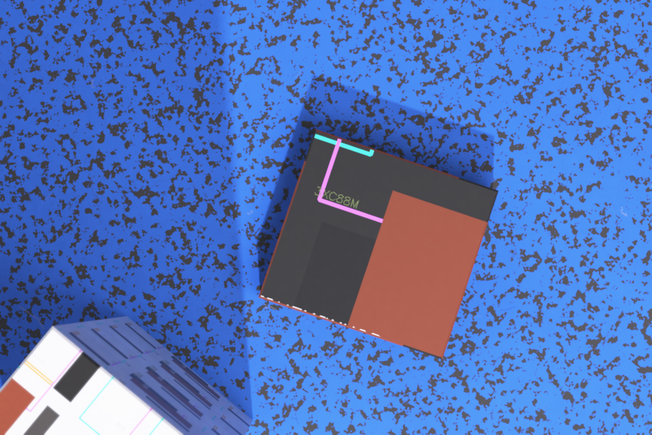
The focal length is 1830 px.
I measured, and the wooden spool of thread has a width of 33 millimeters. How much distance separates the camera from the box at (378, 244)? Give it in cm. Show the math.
Physical span ≈ 8.0 cm
Opposite edges: (287, 213), (470, 275)
Span in pixels = √((470 - 287)² + (275 - 213)²) = 193 px
Distance = focal length × physical span / span in pixels = 1830 × 8.0 / 193 = 75.9 cm
